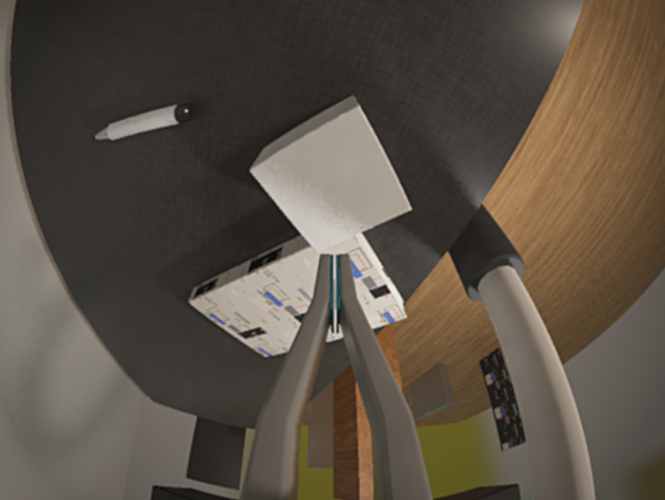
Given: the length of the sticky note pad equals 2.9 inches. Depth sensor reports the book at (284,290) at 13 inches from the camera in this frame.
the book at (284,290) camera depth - 13 inches
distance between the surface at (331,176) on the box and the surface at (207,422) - 125 inches
